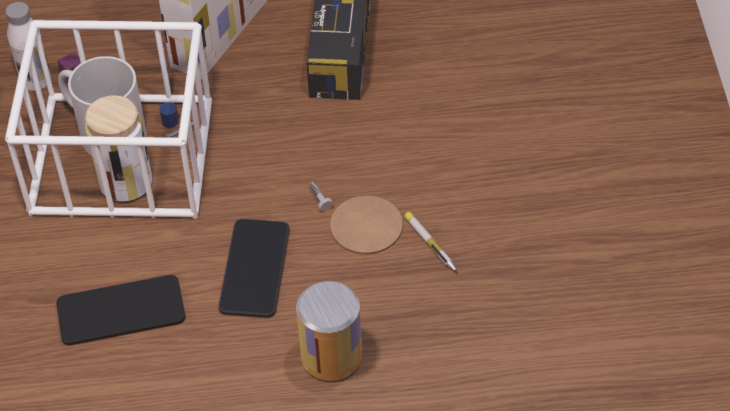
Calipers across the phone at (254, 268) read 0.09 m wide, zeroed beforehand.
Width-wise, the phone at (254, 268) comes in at 0.09 m.
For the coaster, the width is 0.12 m.
